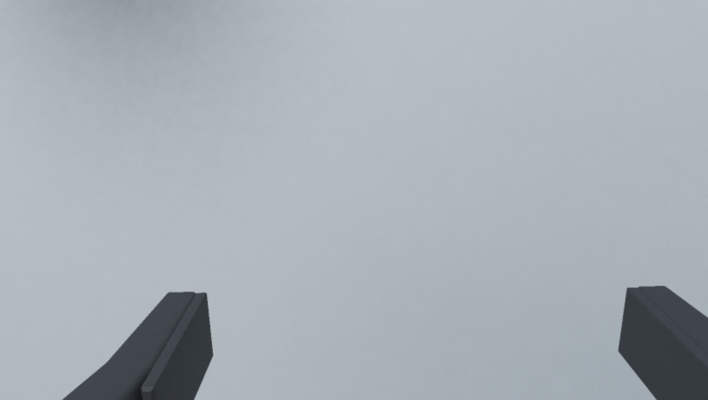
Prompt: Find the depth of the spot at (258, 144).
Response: approximately 21.2 cm

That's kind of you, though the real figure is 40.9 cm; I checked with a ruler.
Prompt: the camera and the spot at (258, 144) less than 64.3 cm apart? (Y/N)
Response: Y

